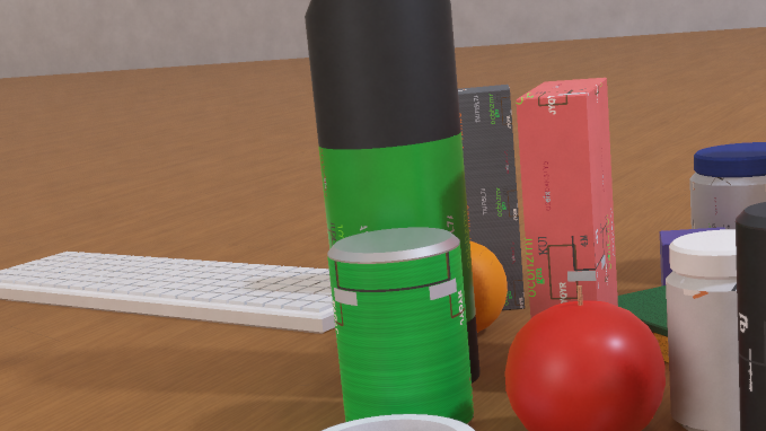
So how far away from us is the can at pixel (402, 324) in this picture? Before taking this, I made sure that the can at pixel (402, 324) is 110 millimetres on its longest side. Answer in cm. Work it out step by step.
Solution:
Real span ~ 11.0 cm, as given
Opposite edges: (392, 229), (407, 413)
Span in the image = sqrt((407 - 392)**2 + (413 - 229)**2) = 185 px
Focal length ~ 1310 px
Distance = focal length * real span / span in the image = 1310 * 11.0 / 185 = 77.9 cm
